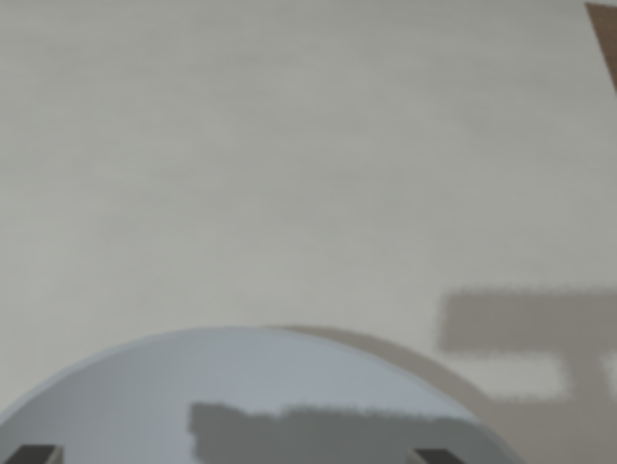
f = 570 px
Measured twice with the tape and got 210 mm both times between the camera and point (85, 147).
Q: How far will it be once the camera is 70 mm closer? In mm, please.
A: 140
